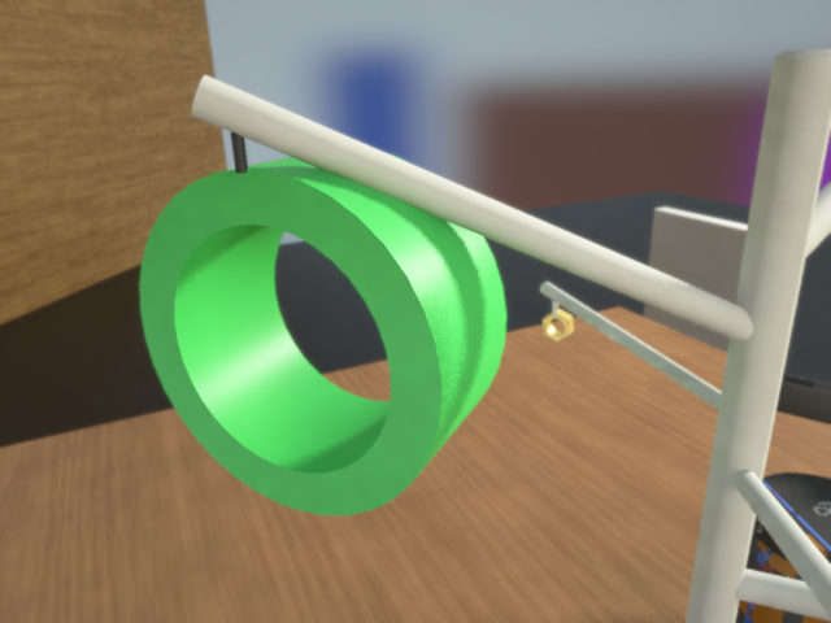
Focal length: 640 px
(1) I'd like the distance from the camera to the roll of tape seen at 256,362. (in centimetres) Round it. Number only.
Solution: 22
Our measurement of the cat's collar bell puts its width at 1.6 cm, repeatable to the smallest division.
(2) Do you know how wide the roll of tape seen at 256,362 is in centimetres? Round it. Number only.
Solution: 11
